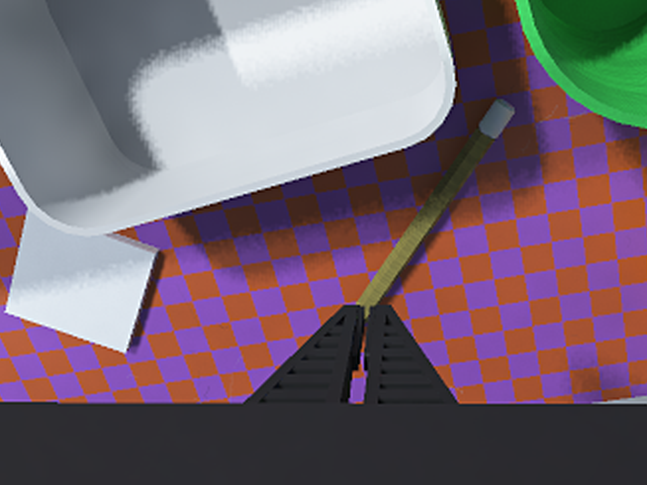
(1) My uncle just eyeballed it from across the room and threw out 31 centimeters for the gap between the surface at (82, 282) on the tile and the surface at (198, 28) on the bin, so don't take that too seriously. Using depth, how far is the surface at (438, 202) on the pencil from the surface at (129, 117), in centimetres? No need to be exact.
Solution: 13 centimeters.
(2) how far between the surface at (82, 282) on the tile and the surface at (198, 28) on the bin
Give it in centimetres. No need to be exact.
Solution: 13 centimeters.
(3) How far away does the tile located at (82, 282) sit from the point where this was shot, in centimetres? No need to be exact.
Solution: 30 centimeters.
